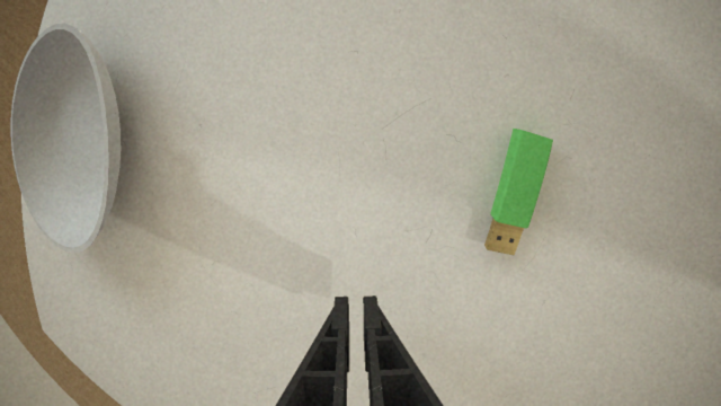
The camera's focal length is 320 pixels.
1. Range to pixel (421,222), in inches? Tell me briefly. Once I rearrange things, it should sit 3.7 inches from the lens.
It's about 4.7 inches away.
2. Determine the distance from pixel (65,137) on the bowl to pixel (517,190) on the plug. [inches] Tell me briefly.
Looks like 9.2 inches.
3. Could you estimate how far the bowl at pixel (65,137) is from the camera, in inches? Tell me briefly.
Approximately 5.1 inches.
